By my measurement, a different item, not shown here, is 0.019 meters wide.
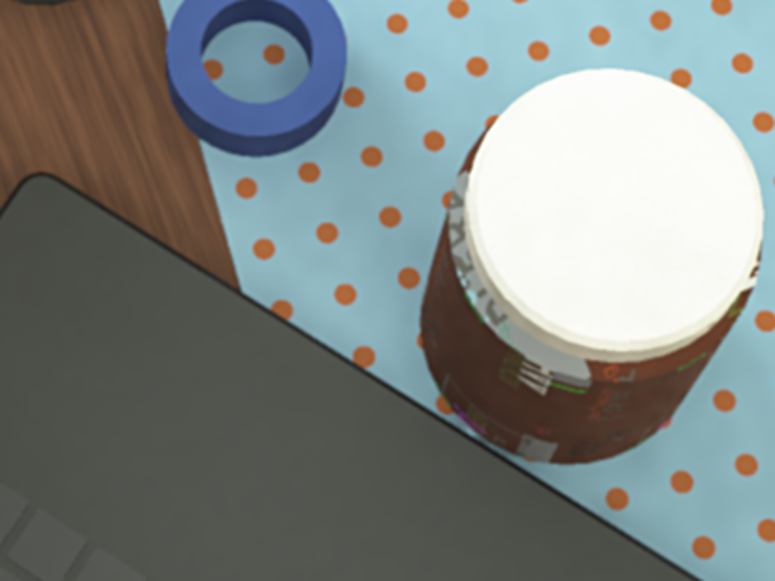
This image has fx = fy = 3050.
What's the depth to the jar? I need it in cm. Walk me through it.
Physical size ≈ 7.5 cm
Edge pixels: (452, 199), (725, 335)
Size in pixels = √((725 - 452)² + (335 - 199)²) = 305 px
Distance = focal length × physical size / size in pixels = 3050 × 7.5 / 305 = 75.0 cm
